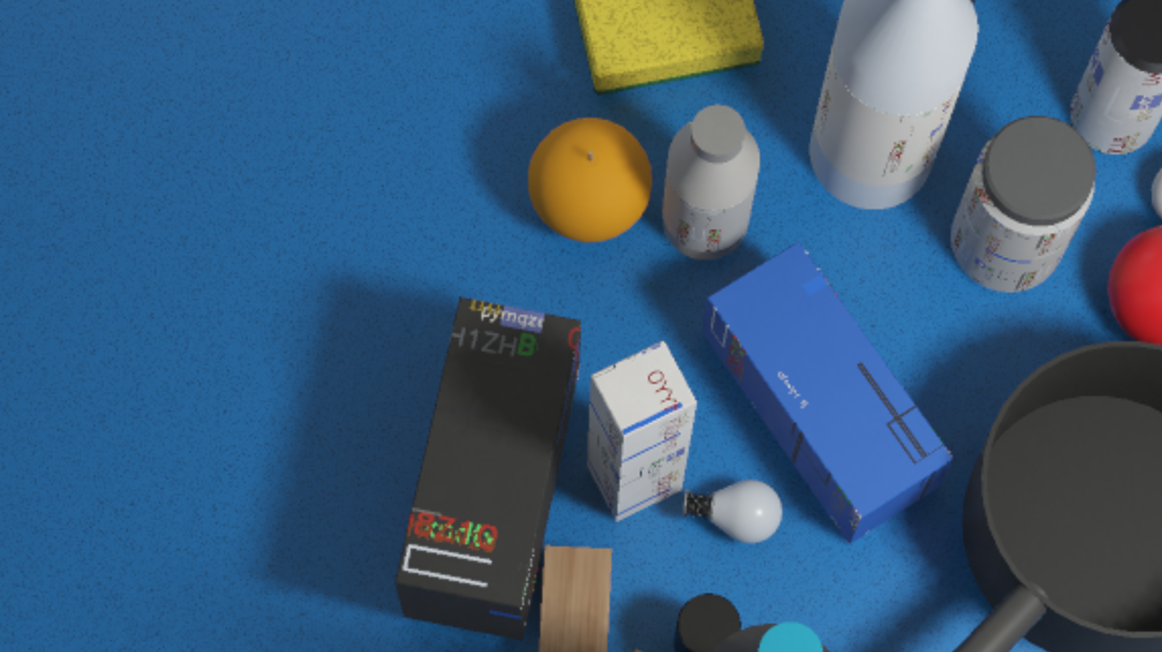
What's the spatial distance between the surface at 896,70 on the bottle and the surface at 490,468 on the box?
1 foot
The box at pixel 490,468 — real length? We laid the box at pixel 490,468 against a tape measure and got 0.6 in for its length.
It looks closer to 0.6 feet, so I'd double-check that 0.6 in.
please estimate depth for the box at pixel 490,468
4.9 feet
